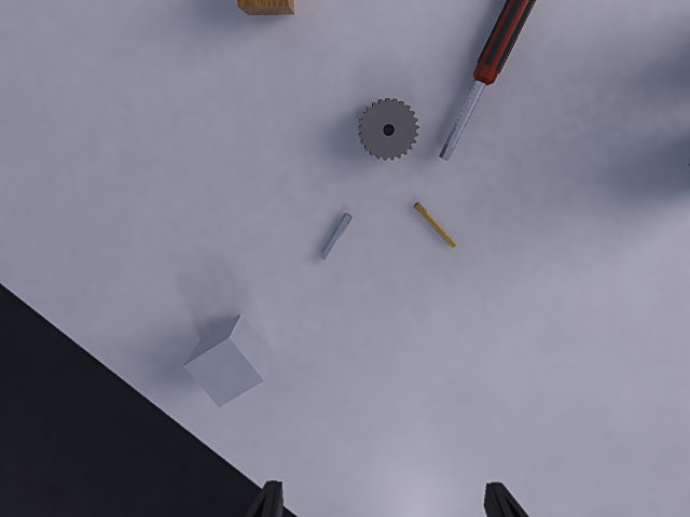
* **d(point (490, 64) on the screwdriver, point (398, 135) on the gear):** 73 millimeters
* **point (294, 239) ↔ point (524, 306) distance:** 188 millimeters
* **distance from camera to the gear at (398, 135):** 327 millimeters
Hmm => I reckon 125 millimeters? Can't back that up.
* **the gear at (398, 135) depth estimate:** 327 millimeters
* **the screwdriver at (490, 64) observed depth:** 316 millimeters
